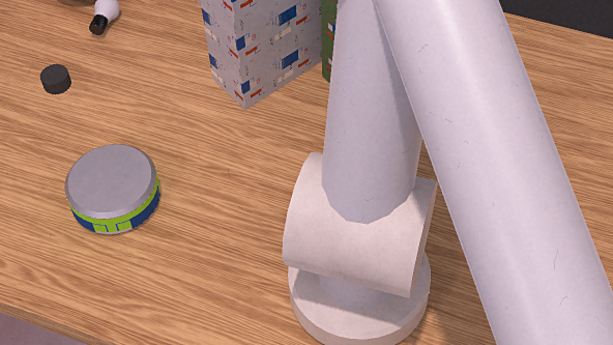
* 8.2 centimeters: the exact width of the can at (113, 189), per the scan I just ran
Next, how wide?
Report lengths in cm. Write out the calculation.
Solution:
Physical size = 8.2 cm (as stated)
Answer: 8.2 cm
